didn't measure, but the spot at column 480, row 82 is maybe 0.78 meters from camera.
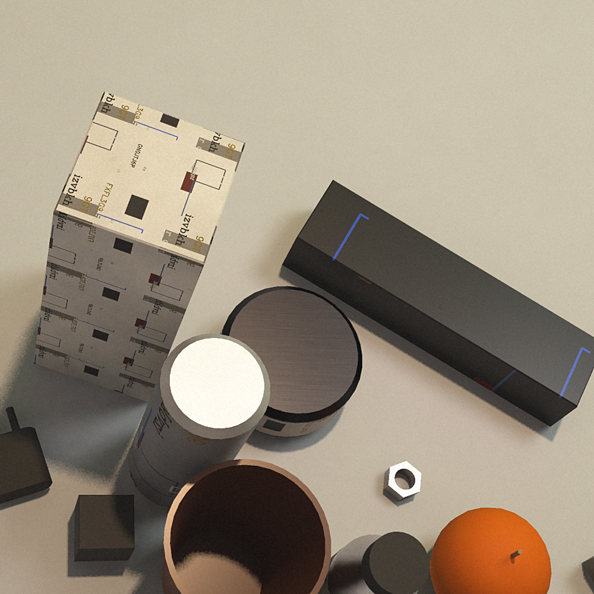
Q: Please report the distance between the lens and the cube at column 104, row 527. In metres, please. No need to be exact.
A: 0.62
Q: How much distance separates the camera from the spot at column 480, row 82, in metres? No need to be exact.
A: 0.85
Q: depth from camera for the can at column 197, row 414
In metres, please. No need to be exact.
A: 0.55
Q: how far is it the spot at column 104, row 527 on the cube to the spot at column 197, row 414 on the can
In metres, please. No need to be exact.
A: 0.11
